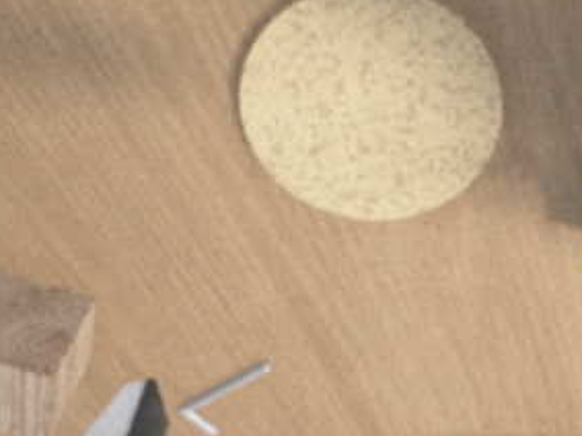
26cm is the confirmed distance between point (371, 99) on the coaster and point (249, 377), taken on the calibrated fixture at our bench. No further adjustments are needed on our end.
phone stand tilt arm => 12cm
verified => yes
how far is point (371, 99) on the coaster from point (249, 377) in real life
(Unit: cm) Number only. 26
